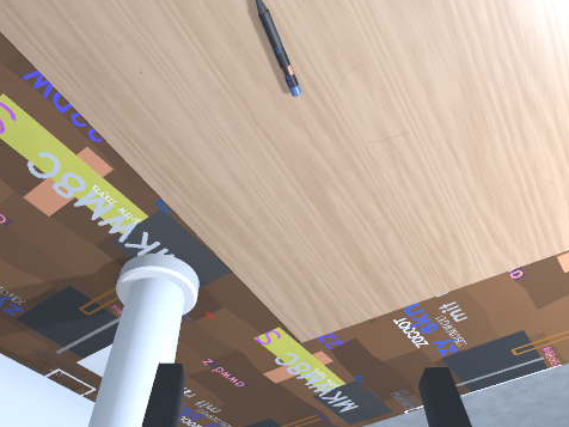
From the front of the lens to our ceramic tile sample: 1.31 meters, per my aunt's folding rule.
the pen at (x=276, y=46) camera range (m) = 0.33
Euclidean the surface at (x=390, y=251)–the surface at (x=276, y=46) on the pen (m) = 0.26
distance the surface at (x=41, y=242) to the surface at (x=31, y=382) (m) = 0.27
